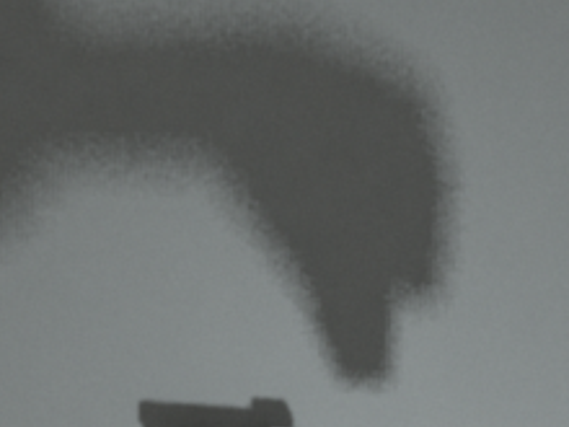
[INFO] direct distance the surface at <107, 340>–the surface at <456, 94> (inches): 3
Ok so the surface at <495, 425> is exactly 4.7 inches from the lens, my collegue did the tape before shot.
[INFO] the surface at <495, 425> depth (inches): 4.7
